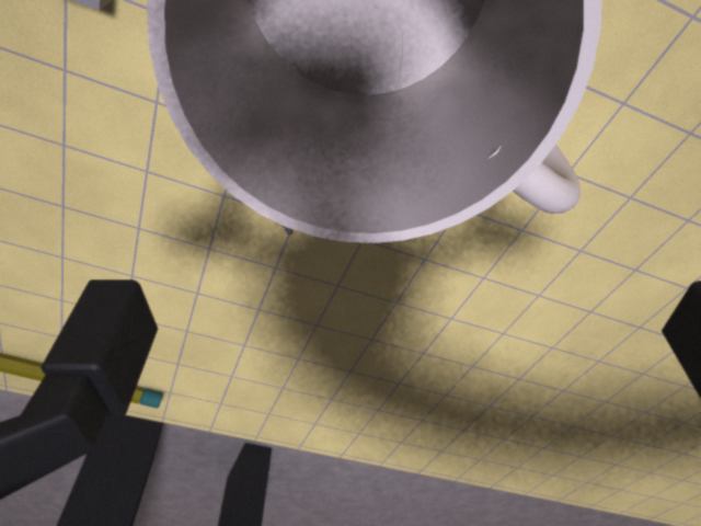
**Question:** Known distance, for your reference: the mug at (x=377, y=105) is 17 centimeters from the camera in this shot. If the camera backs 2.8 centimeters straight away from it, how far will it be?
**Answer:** 19.8 centimeters

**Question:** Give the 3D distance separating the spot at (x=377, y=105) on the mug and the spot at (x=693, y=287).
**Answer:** 11.5 centimeters

